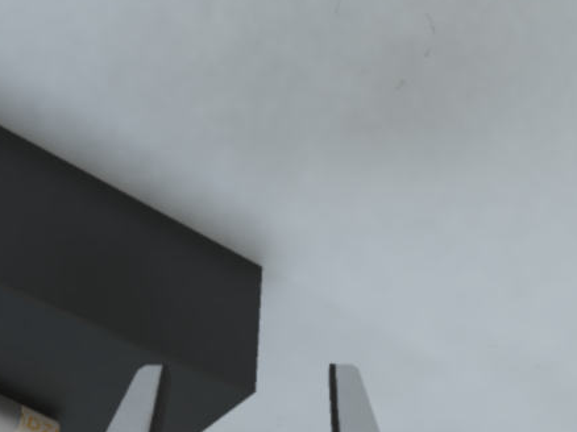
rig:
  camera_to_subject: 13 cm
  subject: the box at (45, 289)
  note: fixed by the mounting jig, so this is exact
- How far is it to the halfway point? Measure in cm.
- 6.5cm
